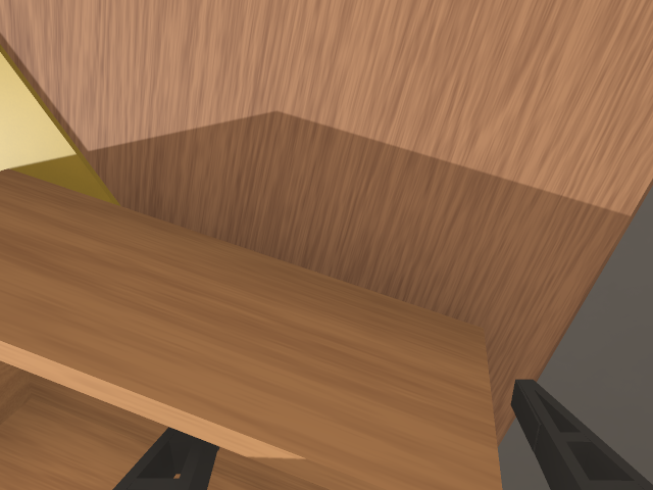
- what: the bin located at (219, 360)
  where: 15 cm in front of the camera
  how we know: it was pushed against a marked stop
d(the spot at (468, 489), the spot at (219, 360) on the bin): 8.2 cm
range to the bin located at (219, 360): 15 cm
